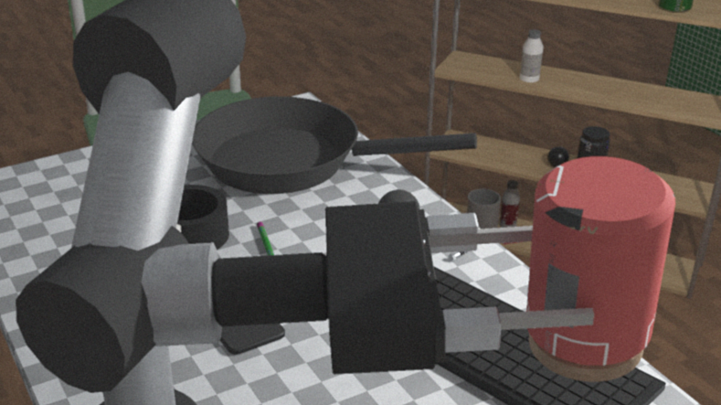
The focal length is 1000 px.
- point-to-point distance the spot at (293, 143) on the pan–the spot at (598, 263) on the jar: 93 cm
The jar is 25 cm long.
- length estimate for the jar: 25 cm
